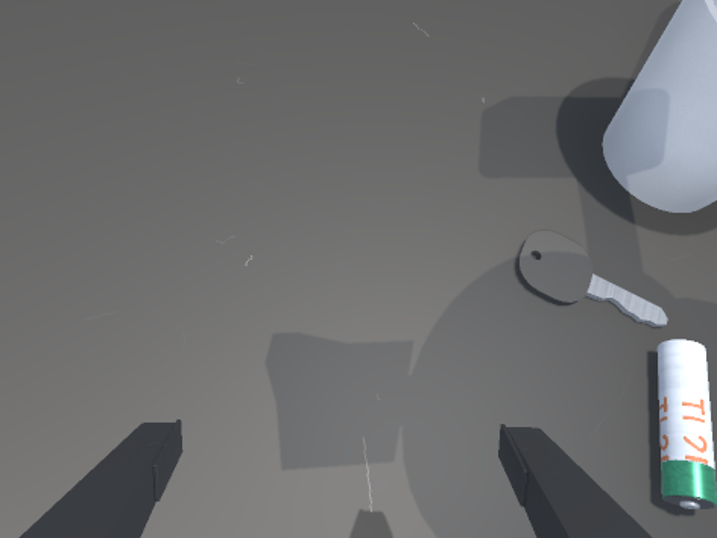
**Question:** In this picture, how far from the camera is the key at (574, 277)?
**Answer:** About 21.9cm.

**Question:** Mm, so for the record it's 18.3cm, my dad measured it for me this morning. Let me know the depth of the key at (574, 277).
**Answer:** Depth: 18.3cm.

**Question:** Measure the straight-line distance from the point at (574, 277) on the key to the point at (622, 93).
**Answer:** Straight line: 8.9cm.

